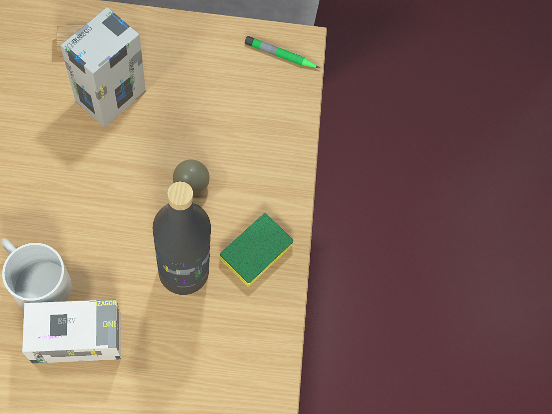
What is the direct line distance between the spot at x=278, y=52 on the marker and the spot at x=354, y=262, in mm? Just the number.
822
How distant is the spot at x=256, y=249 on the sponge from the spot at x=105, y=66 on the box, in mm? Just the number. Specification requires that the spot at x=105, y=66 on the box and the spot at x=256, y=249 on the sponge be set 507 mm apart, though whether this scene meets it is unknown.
346
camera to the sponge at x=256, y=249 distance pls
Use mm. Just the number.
1284
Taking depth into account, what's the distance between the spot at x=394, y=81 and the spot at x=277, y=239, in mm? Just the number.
1151
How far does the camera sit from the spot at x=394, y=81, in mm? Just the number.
2326
